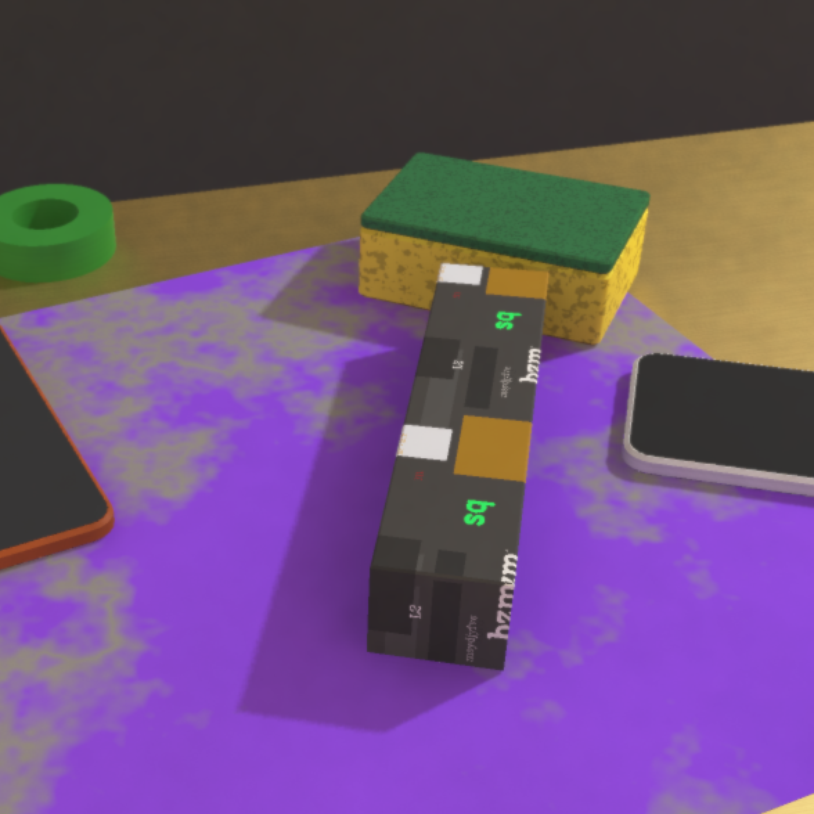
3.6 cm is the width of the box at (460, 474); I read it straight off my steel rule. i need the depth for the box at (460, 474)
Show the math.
Actual span = 3.6 cm (from the question)
Opposite edges: (396, 457), (527, 471)
Span in the image = √((527 - 396)² + (471 - 457)²) = 132 px
Focal length ≈ 1400 px
Distance = focal length · actual span / span in the image = 1400 · 3.6 / 132 = 38.2 cm
